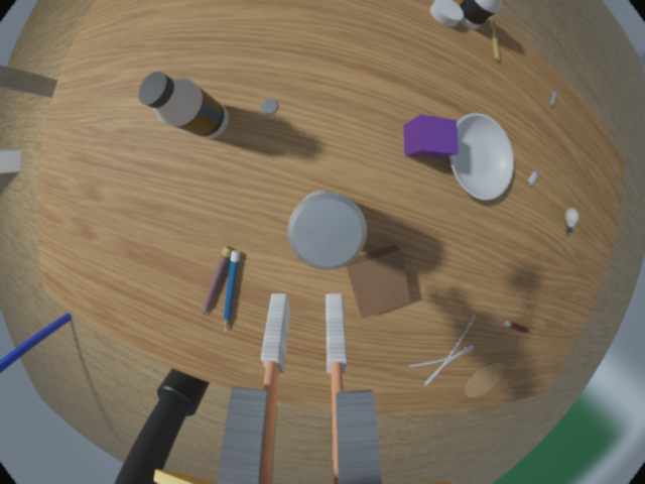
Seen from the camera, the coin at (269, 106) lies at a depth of 25.4 cm.
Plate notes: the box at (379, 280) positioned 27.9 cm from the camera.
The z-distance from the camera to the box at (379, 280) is 27.9 cm.
